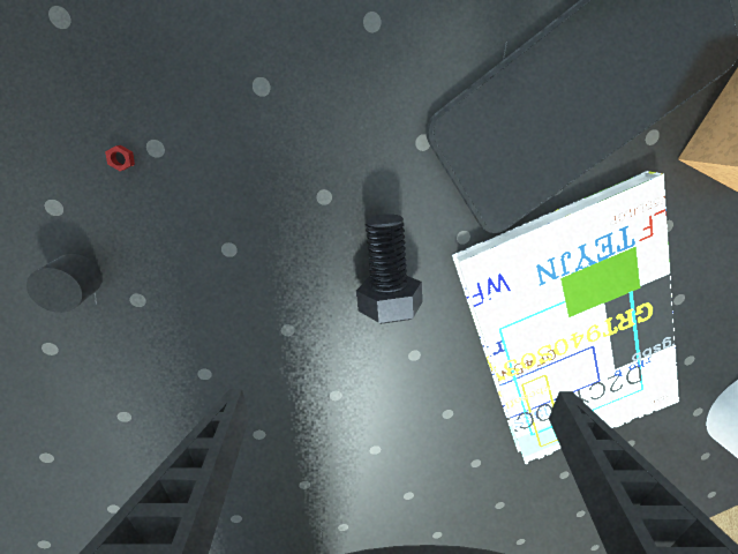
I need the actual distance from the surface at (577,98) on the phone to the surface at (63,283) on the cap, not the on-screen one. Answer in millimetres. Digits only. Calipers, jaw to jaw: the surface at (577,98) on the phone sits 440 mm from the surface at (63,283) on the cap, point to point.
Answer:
440
